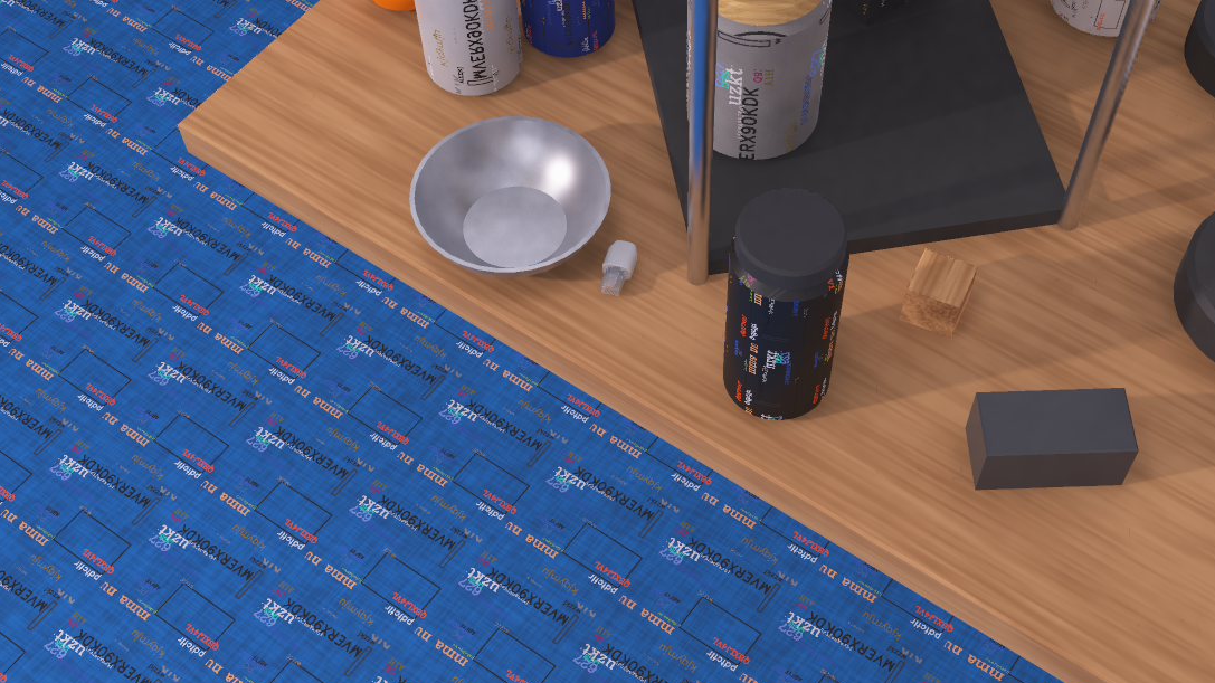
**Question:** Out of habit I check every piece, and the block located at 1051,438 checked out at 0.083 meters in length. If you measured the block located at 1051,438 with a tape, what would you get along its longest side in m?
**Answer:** 0.083 meters.

